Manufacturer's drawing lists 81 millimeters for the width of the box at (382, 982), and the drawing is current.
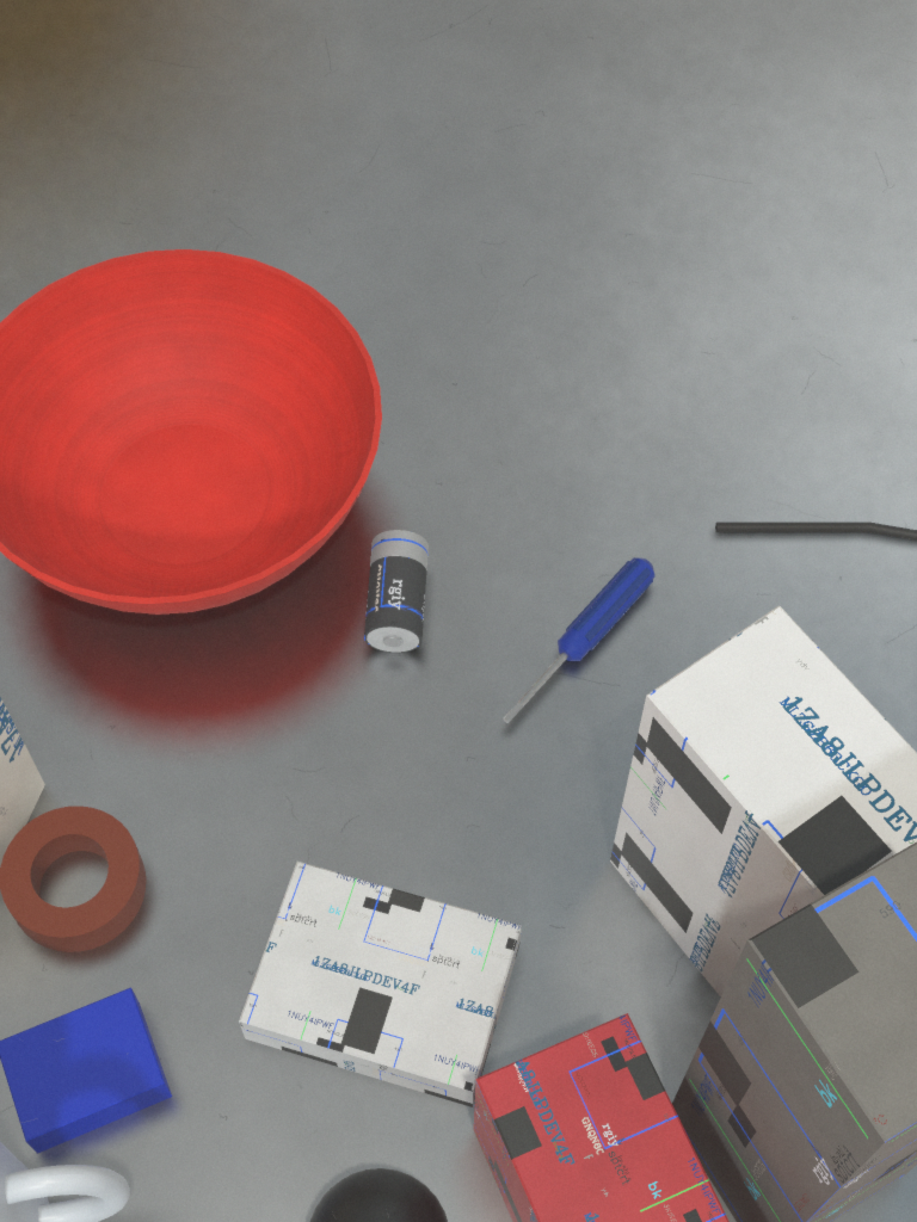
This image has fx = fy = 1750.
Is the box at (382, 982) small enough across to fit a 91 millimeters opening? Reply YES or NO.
YES

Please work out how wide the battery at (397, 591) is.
21 millimeters

